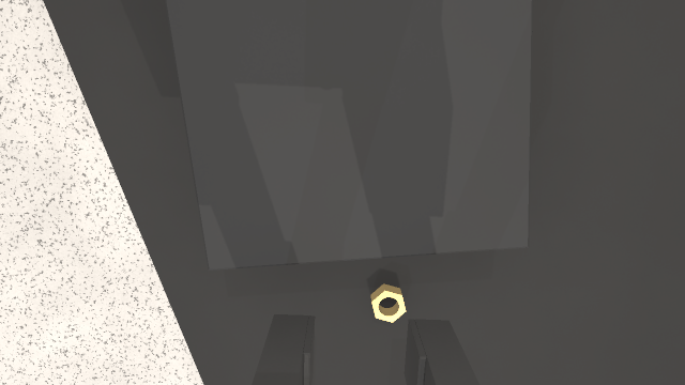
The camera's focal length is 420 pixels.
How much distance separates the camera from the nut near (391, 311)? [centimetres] 17.8 centimeters
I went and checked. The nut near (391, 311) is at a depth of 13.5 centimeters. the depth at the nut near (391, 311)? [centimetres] 13.5 centimeters
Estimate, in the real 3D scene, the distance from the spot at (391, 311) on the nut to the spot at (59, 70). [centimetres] 12.3 centimeters
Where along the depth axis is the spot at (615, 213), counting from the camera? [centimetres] 13 centimeters
